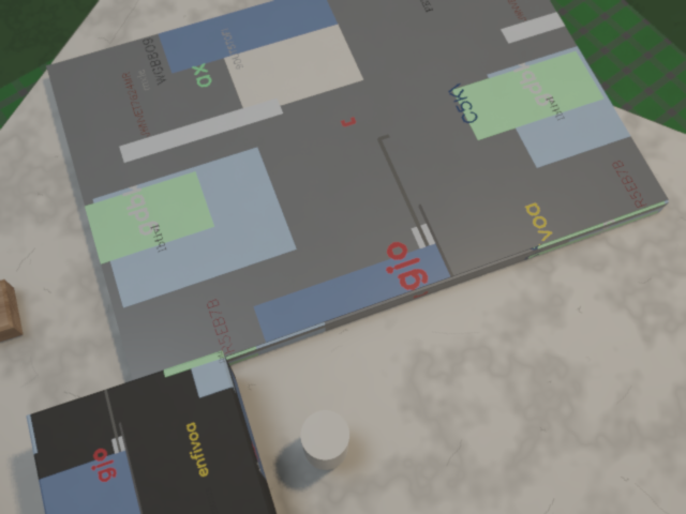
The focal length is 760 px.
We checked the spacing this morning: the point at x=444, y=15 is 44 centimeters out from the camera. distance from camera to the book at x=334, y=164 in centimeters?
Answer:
40.2 centimeters.
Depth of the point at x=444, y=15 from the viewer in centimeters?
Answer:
44 centimeters.
